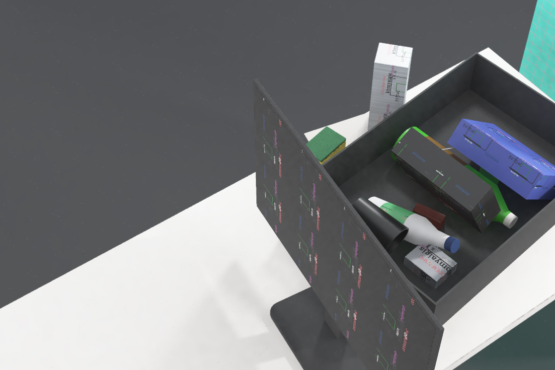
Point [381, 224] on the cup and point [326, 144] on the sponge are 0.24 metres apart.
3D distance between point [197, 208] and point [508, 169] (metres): 0.5
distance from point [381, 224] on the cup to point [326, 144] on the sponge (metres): 0.24
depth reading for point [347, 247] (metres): 1.27
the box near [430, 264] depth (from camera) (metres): 1.54
